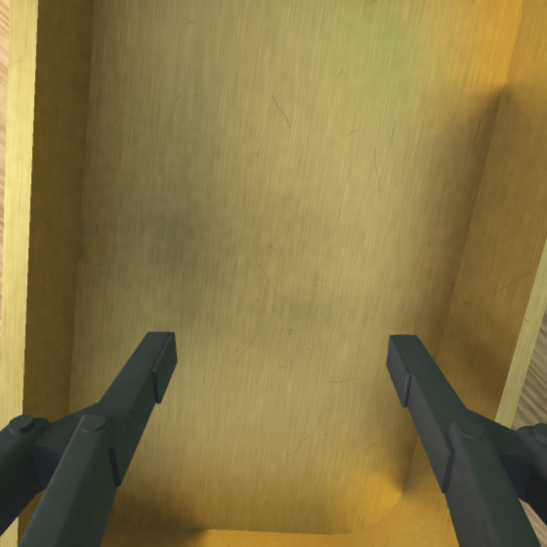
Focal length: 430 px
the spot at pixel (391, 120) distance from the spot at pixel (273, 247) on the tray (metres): 0.06
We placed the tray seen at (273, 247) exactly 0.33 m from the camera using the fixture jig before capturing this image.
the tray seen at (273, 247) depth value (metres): 0.33
